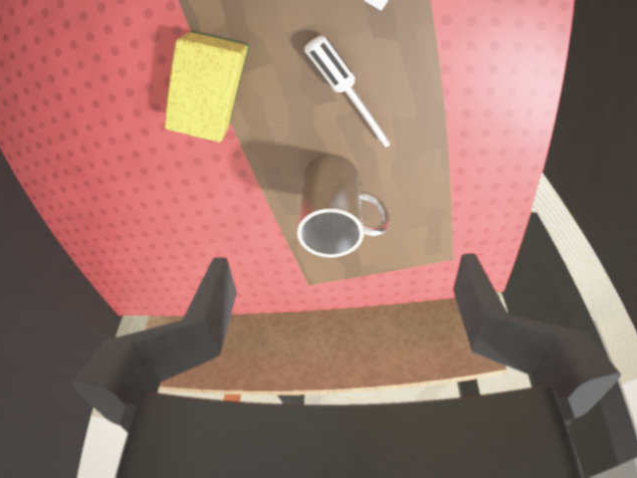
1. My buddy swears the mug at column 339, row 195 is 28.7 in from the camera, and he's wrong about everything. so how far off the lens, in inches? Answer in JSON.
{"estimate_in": 14.1}
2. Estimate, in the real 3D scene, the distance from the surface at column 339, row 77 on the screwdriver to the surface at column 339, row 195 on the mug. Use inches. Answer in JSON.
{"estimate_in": 4.6}
